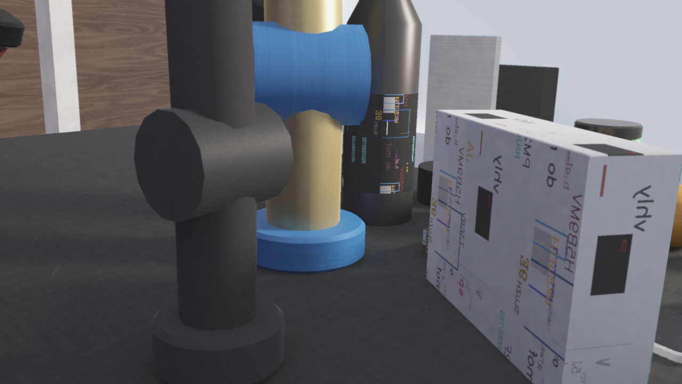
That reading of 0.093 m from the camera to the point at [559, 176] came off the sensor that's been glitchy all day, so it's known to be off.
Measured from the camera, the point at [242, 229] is 0.391 m away.
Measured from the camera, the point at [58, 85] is 1.66 m away.
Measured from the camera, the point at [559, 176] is 0.376 m away.
